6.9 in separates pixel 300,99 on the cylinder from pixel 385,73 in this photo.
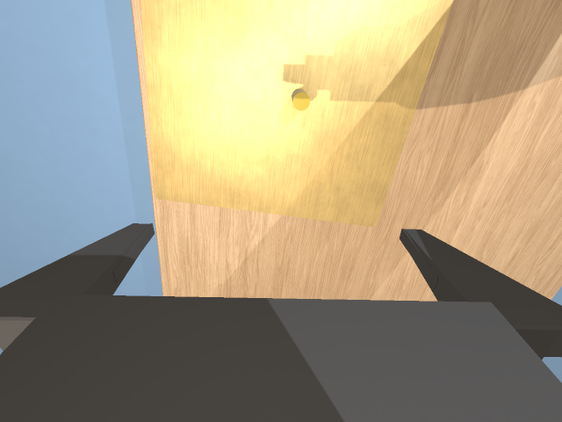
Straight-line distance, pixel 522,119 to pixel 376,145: 10.7 in.
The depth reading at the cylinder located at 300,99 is 17.7 in.
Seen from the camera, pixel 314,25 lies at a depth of 18.5 in.
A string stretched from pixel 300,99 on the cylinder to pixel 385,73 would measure 6.9 in.
